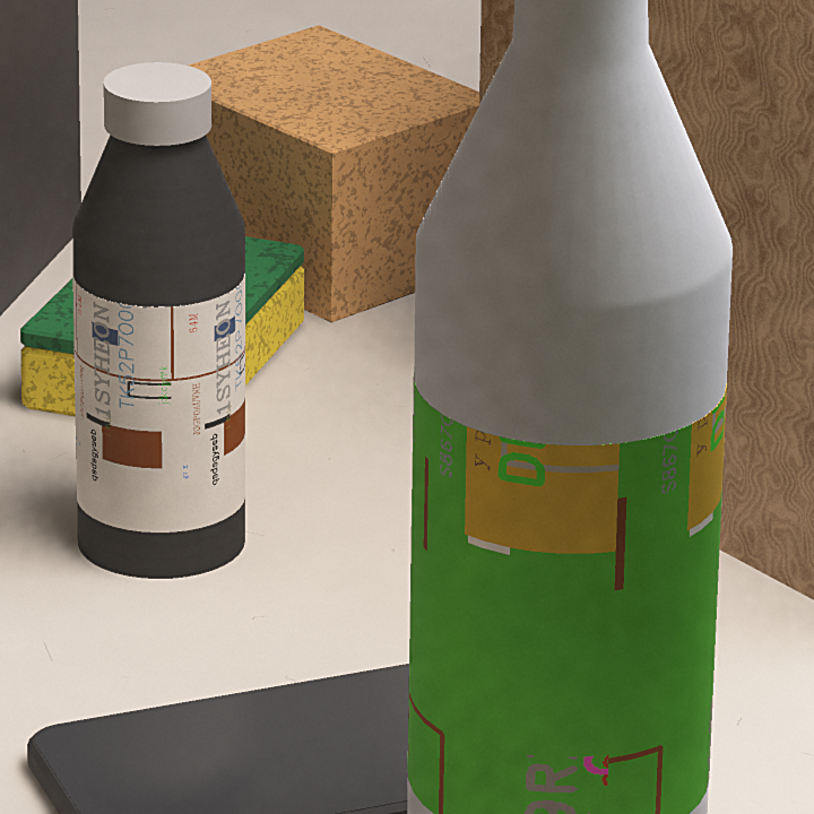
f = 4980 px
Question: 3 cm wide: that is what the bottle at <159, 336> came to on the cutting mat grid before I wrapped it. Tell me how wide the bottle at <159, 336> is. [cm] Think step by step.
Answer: Real size ~ 3.0 cm (from the question)
There's nothing to calculate: the width is 3.0 cm.
